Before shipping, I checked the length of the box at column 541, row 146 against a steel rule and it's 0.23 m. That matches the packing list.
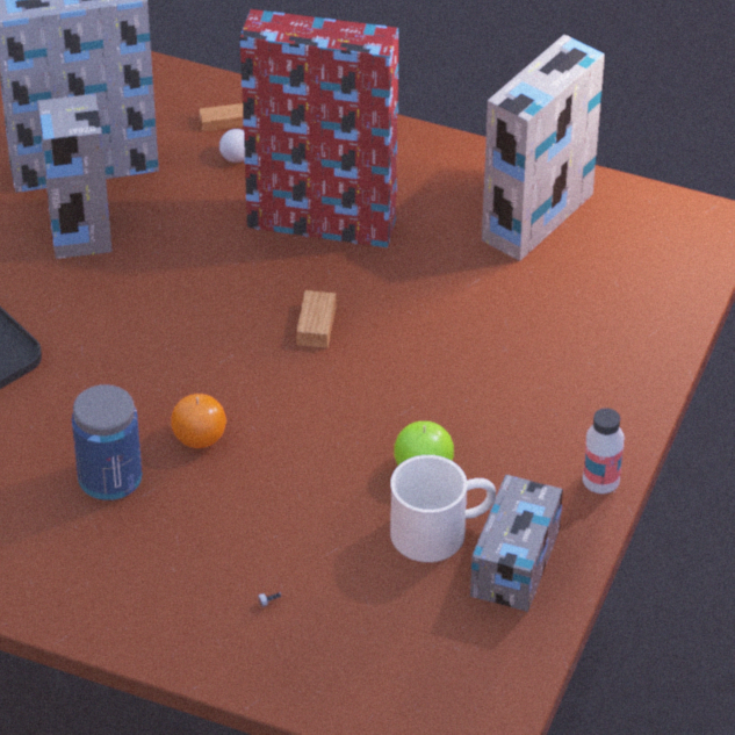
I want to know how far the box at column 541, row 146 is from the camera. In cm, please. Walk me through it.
Actual size = 23.0 cm (as stated)
Edge pixels: (532, 248), (548, 49)
Size in the image = √((548 − 532)² + (248 − 49)²) = 200 px
Focal length ≈ 2850 px
Distance from the camera = focal length × actual size / size in the image = 2850 × 23.0 / 200 = 327.8 cm
